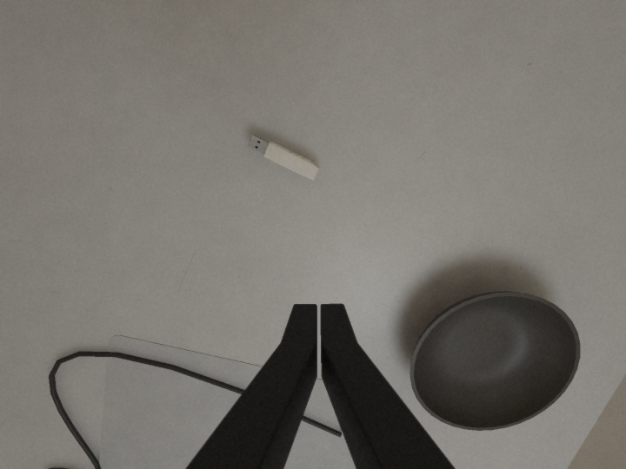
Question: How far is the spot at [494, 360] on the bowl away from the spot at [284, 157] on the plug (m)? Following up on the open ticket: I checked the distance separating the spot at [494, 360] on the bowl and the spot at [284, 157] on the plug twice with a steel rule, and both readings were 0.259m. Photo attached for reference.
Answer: 0.259m.

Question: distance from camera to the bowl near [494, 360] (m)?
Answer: 0.28m.

